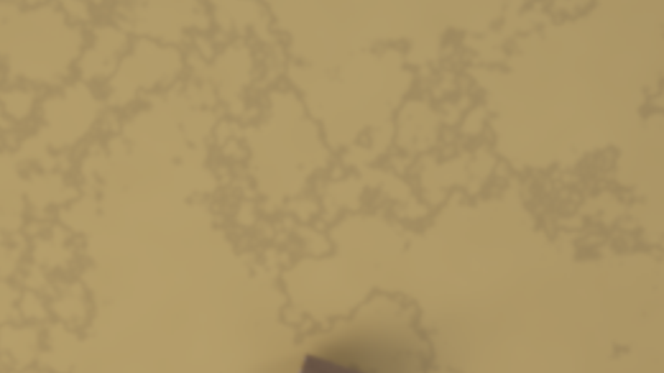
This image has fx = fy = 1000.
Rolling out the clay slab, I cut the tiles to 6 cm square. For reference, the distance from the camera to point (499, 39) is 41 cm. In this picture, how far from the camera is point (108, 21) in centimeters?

42.1 cm.

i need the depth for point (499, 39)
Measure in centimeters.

41 cm.

